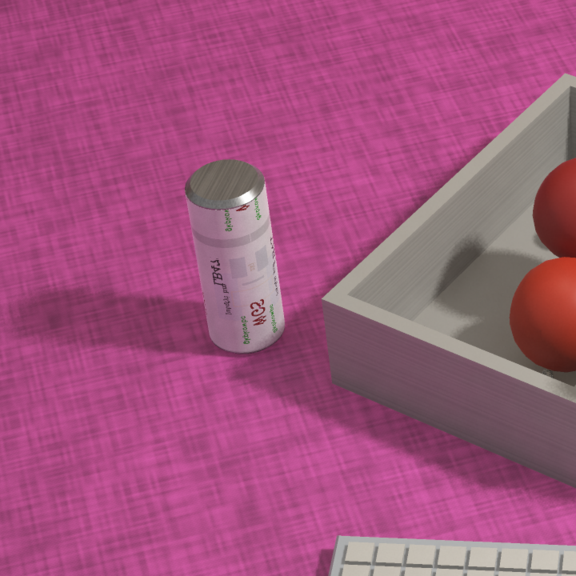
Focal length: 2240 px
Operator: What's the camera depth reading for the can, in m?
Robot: 1.48 meters.
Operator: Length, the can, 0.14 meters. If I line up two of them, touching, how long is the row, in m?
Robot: 0.28 meters.
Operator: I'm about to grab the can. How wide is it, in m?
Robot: 0.05 meters.
